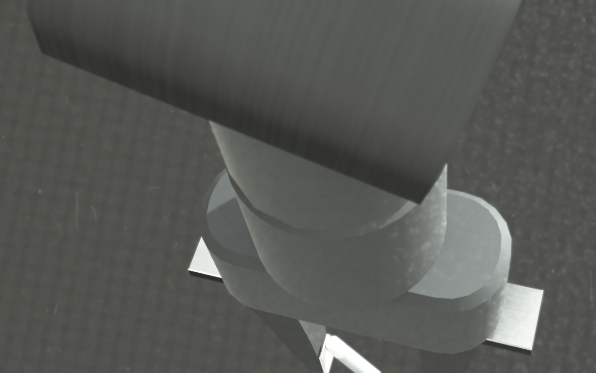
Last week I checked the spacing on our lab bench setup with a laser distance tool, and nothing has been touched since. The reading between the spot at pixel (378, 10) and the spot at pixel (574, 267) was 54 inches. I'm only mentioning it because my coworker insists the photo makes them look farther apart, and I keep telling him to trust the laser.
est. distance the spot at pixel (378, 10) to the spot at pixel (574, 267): 54 inches
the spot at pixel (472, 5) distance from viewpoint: 7.6 inches
